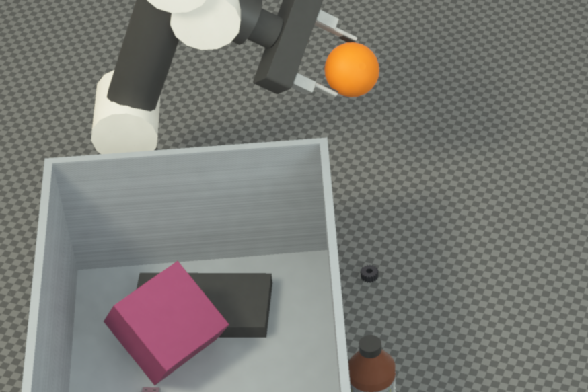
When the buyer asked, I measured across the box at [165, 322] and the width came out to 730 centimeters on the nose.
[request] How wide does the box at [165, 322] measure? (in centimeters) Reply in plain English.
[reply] It looks closer to 13 centimeters, so I'd double-check that 730 centimeters.
